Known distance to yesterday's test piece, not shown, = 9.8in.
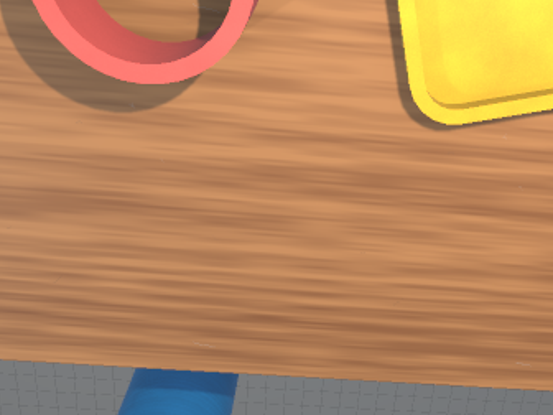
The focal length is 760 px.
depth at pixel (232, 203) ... 16.3in.
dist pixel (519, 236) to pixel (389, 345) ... 3.9in.
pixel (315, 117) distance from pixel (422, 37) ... 2.6in.
